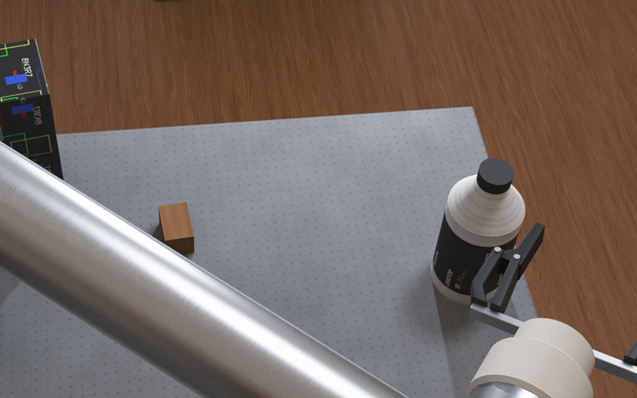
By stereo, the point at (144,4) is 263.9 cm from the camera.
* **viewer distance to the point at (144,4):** 263.9 cm
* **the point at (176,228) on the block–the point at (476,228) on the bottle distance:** 28.1 cm
